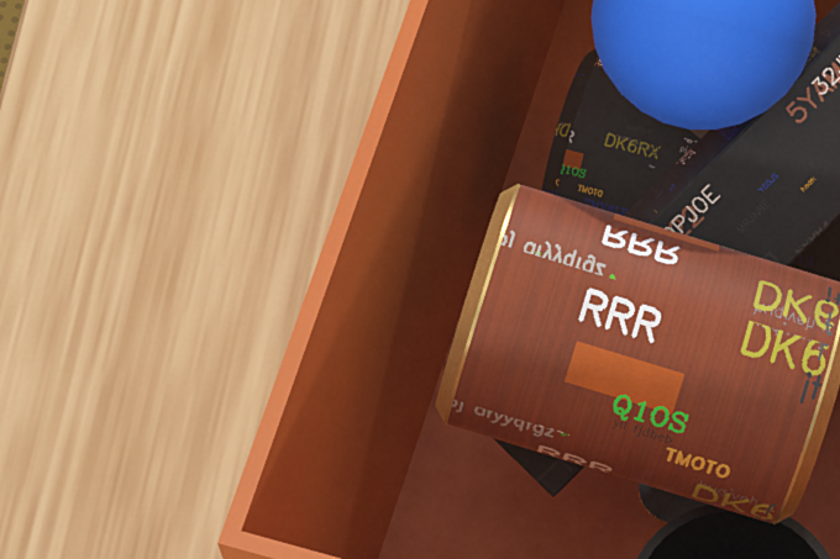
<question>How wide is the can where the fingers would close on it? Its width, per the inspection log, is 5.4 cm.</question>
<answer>5.4 cm</answer>
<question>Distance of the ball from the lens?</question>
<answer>79 cm</answer>
